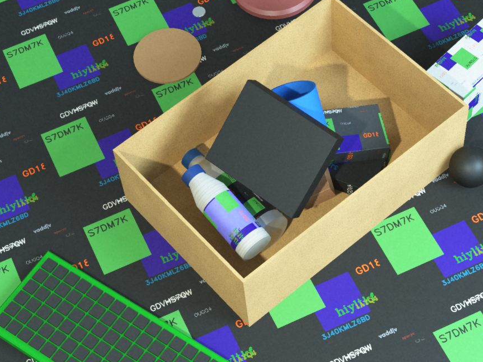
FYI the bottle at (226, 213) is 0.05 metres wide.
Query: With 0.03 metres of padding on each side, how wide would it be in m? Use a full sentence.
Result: Going by the figure you gave, it's 0.11 metres.
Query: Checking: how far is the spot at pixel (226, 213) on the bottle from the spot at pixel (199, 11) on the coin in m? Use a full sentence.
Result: The segment joining the spot at pixel (226, 213) on the bottle and the spot at pixel (199, 11) on the coin has a length of 0.48 metres.
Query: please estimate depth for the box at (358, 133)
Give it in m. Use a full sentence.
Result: The range from the camera to the box at (358, 133) is 1.9 metres.
